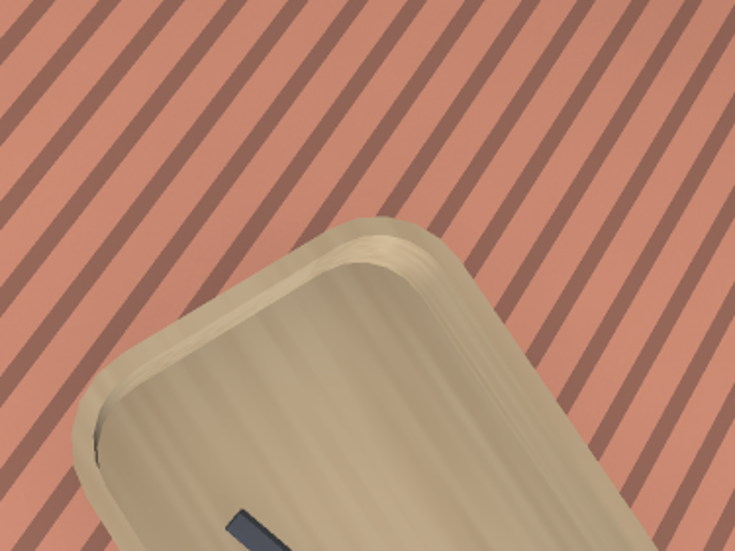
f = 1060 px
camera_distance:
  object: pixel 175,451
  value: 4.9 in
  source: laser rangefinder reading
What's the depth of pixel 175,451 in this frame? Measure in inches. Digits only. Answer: 4.9
